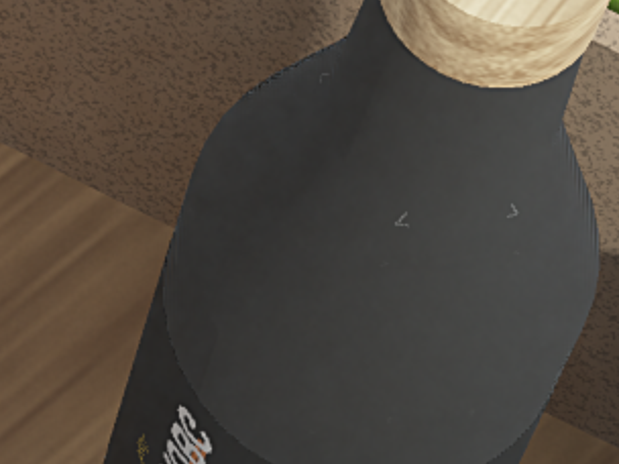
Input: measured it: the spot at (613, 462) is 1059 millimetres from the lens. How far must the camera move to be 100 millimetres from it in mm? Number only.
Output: 959
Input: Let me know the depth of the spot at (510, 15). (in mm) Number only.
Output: 794
